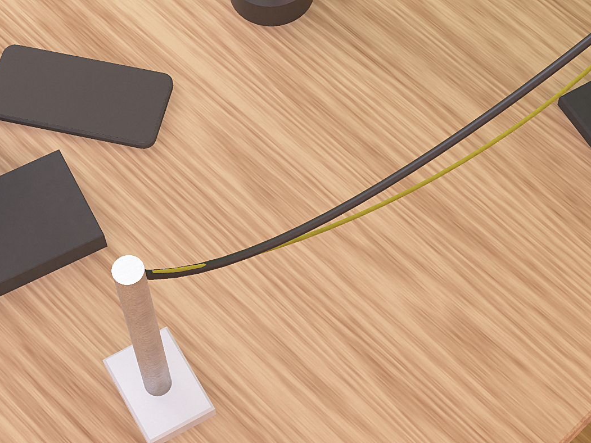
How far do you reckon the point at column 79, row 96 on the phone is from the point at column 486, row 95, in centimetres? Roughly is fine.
32
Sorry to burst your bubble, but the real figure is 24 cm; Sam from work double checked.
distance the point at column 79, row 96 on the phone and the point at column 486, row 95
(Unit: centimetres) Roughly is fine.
24
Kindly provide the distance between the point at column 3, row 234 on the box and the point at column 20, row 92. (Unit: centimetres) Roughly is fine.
10
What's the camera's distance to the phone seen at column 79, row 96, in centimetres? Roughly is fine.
88
